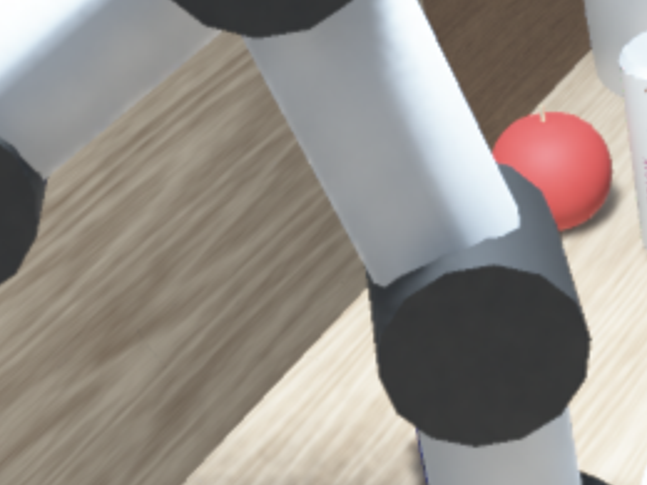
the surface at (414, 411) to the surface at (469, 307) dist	51 millimeters
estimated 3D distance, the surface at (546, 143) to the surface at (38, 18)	443 millimeters
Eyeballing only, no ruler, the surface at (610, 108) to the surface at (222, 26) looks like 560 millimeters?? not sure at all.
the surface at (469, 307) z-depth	731 millimeters
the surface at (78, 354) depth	1358 millimeters
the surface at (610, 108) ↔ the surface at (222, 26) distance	615 millimeters
